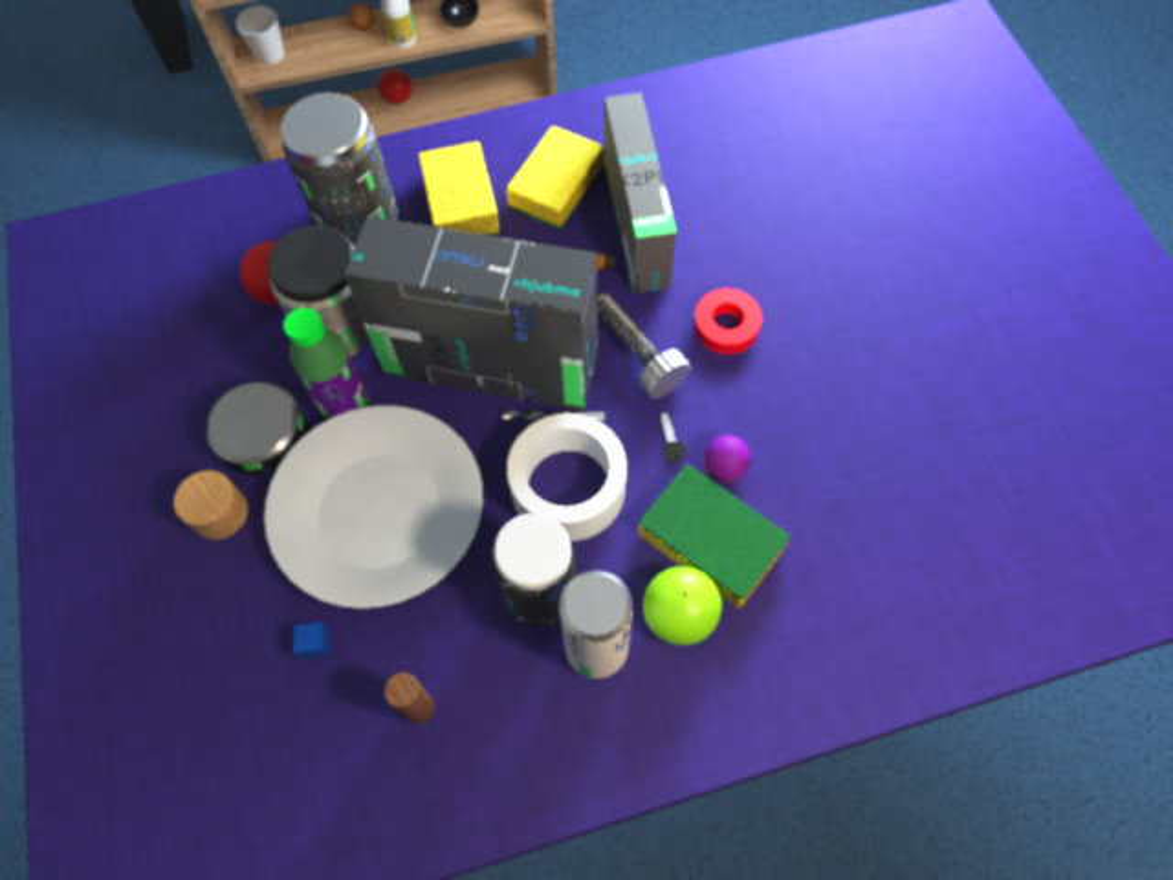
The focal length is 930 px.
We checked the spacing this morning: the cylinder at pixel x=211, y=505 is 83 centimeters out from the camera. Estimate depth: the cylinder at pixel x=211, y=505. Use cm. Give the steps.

Distance from the camera ≈ 83.0 cm (given)
No estimate is needed, so the answer is 83.0 cm.
